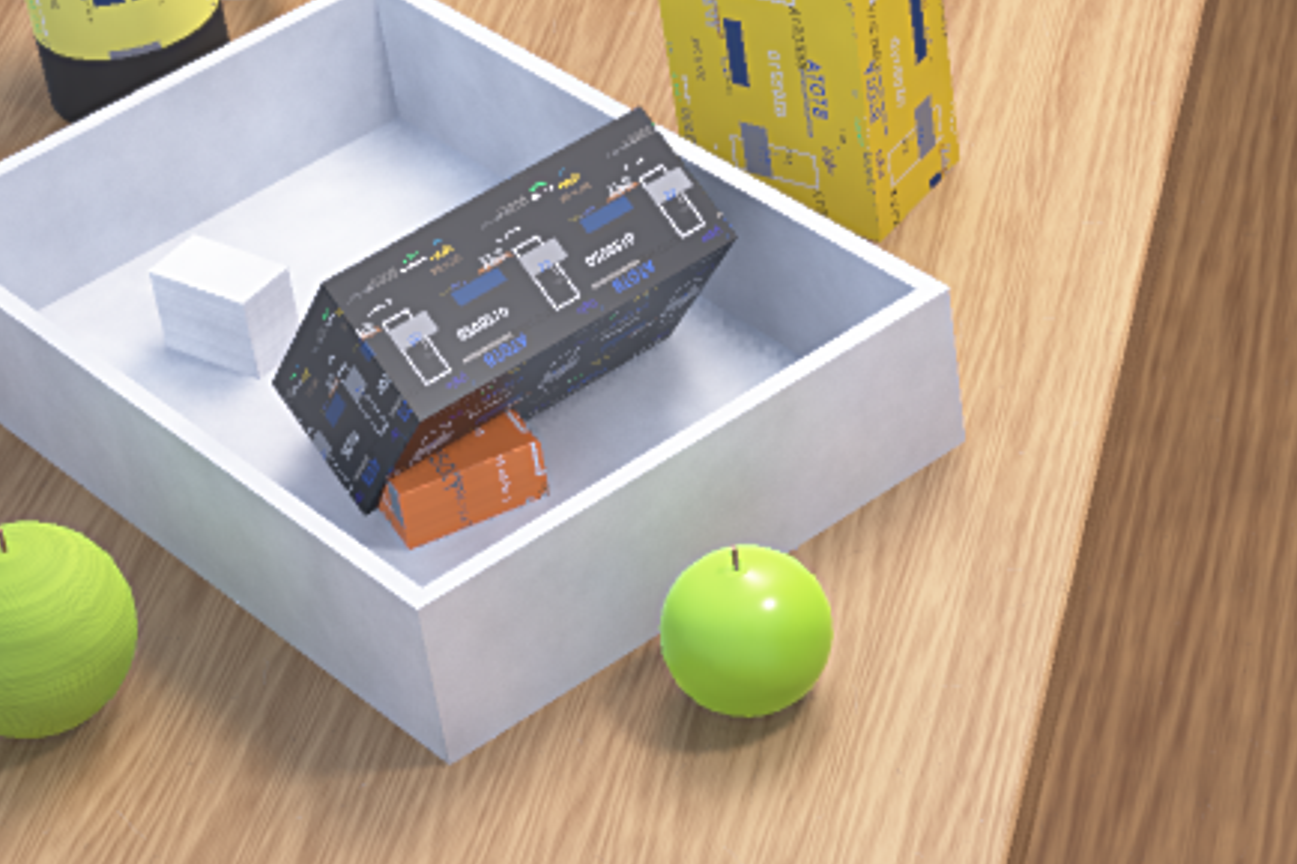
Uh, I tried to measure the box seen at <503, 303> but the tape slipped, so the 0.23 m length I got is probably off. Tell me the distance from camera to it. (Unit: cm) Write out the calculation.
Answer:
Real size ≈ 18.4 cm
Endpoints: (301, 423), (701, 188)
Size in pixels = √((701 - 301)² + (423 - 188)²) = 464 px
Focal length ≈ 4300 px
Depth = focal length · real size / size in pixels = 4300 · 18.4 / 464 = 170.5 cm
